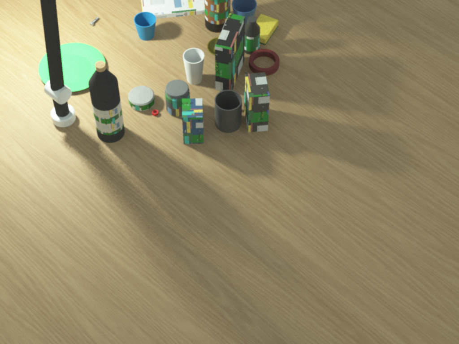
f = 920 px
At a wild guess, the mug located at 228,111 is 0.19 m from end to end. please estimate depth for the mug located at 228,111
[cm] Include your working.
Physical size ~ 13.4 cm
Endpoints: (228, 90), (228, 132)
Size in pixels = 132 - 90 = 42 px
Distance = focal length * physical size / size in pixels = 920 * 13.4 / 42 = 293.5 cm
